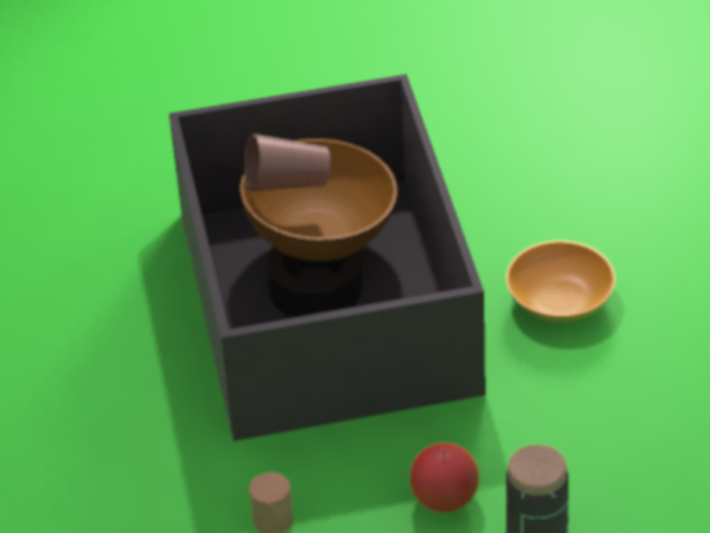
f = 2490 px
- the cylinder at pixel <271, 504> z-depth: 9 feet.
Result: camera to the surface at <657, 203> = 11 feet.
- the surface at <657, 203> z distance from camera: 11 feet.
